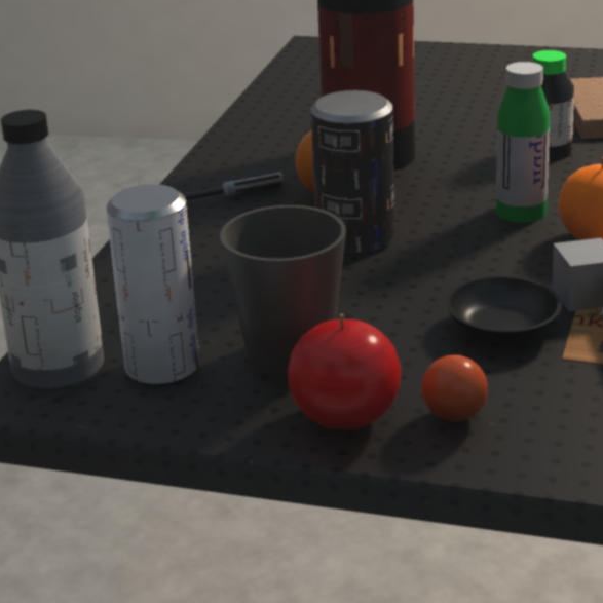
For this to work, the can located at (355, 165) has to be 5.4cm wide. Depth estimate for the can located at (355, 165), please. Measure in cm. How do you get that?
True span ≈ 6.4 cm
Edge pixels: (313, 174), (392, 170)
Span in pixels = √((392 − 313)² + (174 − 170)²) = 79 px
Focal length ≈ 1340 px
Distance from the camera = focal length × true span / span in pixels = 1340 × 6.4 / 79 = 108.6 cm
